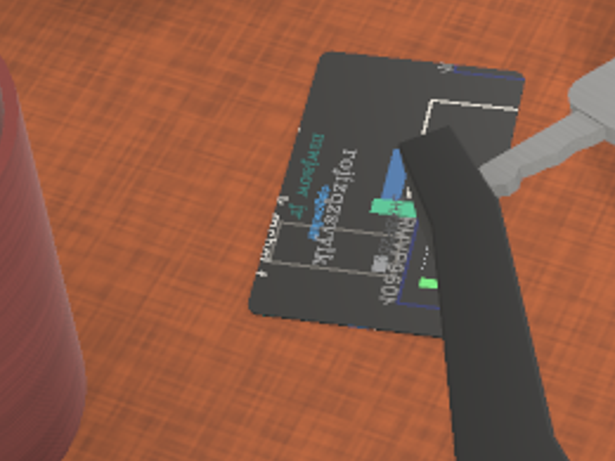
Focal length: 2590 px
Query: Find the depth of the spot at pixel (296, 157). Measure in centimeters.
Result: 65 cm
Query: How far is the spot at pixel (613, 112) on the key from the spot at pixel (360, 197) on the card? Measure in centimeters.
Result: 22.3 cm
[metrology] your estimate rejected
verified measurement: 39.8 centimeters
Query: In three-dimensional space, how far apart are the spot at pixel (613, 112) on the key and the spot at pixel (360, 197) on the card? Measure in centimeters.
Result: 39.8 cm
